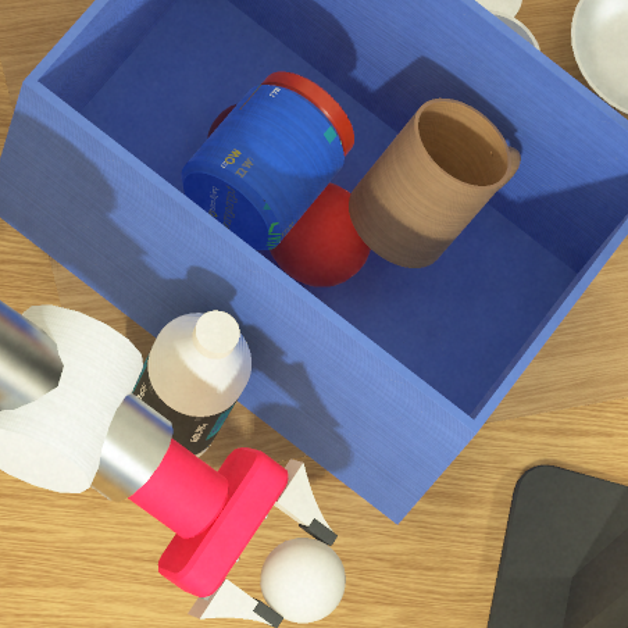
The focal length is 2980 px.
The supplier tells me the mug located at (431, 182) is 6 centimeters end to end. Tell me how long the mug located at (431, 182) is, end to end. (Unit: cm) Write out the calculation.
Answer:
Physical size = 6.0 cm (as stated)
There's nothing to calculate: the length is 6.0 cm.
